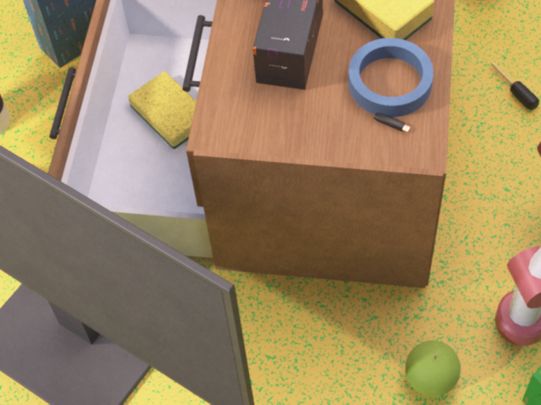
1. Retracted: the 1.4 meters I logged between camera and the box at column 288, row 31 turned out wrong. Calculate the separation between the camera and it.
1.3 meters
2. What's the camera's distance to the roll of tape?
1.36 meters
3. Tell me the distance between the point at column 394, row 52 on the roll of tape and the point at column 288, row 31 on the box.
0.14 meters
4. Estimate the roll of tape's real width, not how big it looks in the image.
0.1 meters
